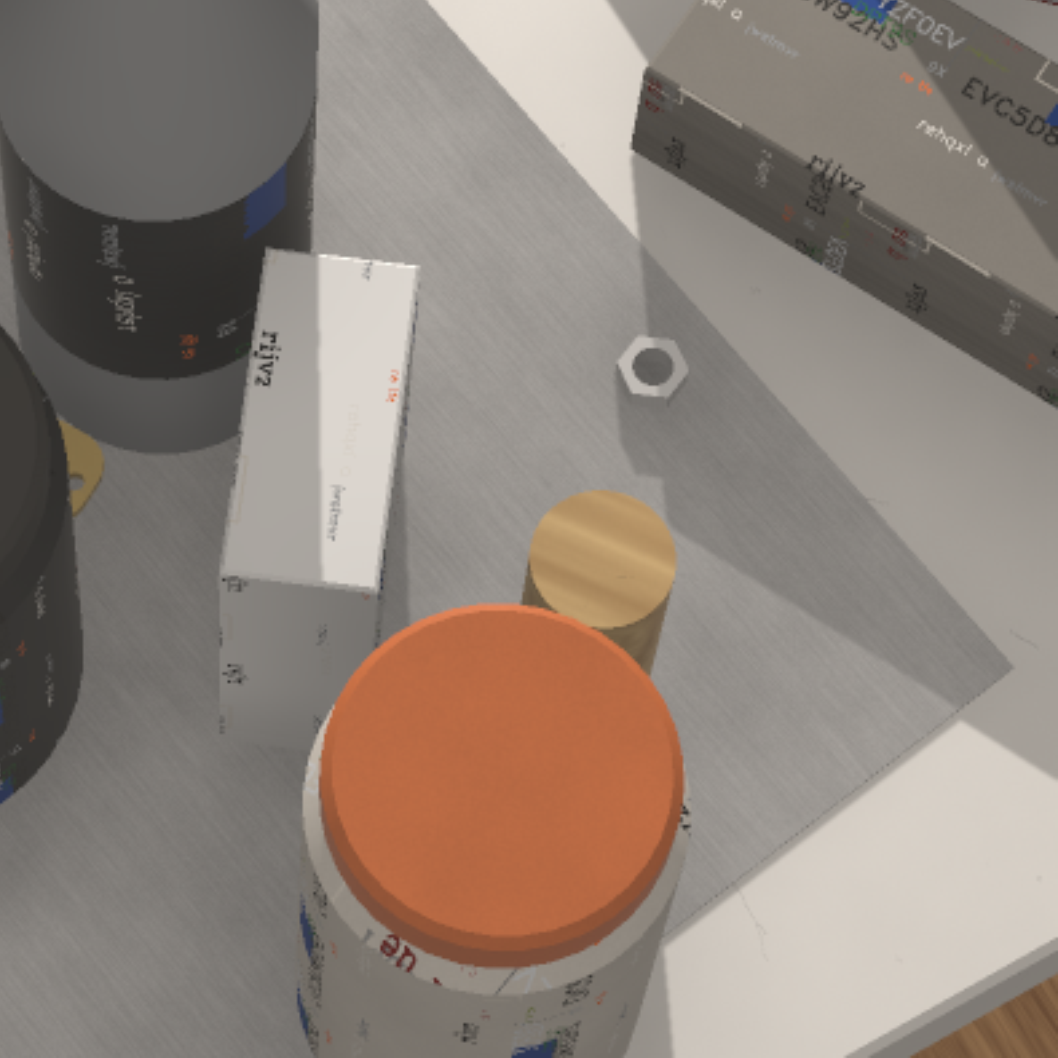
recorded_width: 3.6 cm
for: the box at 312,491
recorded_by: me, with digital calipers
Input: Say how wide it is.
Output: 3.6 cm
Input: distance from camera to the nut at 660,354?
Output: around 120.5 cm
